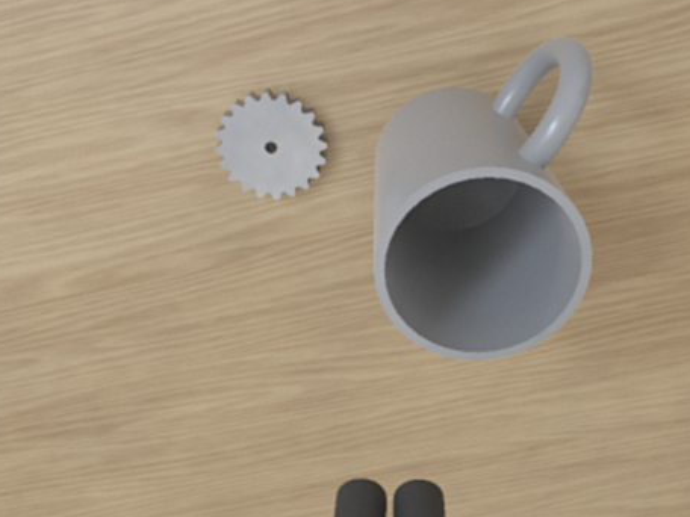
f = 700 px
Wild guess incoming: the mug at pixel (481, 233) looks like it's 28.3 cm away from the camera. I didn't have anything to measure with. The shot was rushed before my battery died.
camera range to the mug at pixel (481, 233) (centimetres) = 29.7
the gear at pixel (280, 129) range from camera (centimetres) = 28.5
